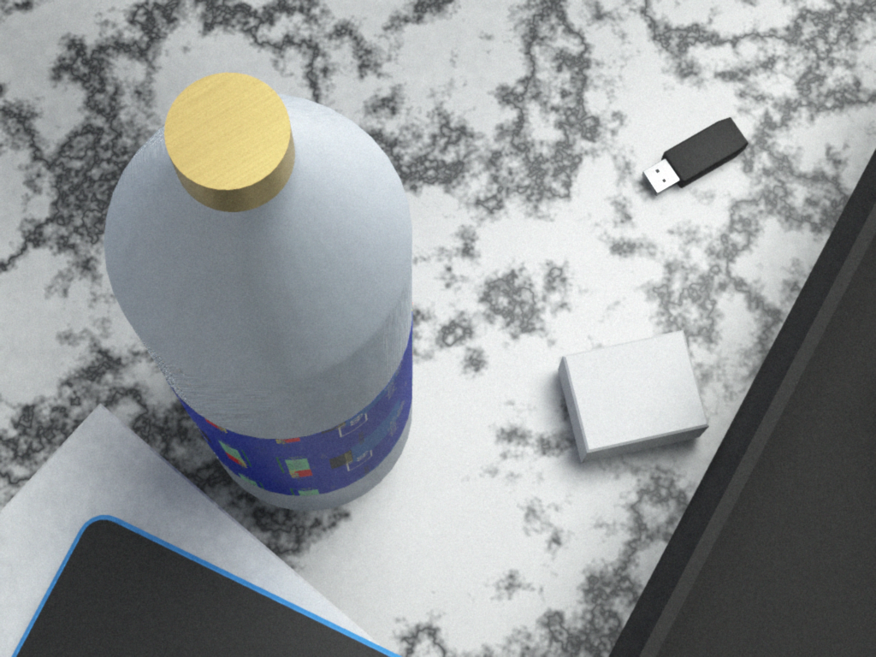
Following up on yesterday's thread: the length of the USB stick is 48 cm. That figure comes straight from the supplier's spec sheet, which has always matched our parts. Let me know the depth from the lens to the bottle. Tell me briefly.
About 415 mm from the camera.
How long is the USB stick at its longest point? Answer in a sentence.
It looks closer to 48 mm, so I'd double-check that 48 cm.
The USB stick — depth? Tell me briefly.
Close to 701 mm.
